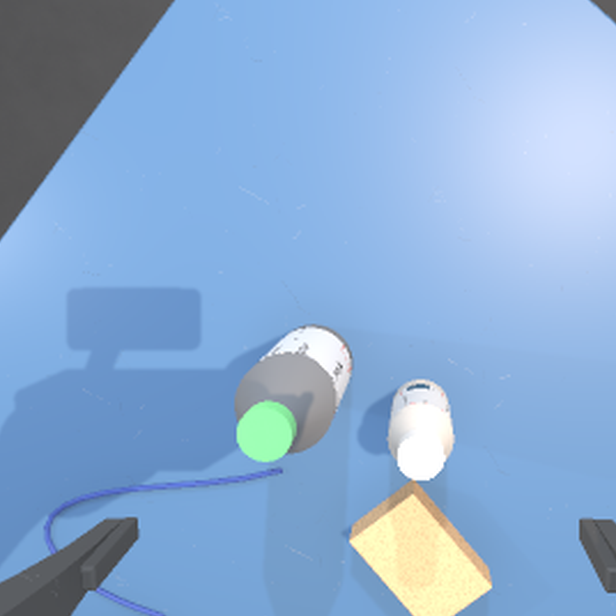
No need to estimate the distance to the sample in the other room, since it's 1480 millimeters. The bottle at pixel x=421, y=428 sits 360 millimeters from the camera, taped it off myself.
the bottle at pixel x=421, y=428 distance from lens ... 360 millimeters.
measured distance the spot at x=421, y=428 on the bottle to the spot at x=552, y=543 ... 162 millimeters.
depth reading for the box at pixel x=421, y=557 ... 429 millimeters.
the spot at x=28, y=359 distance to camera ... 480 millimeters.
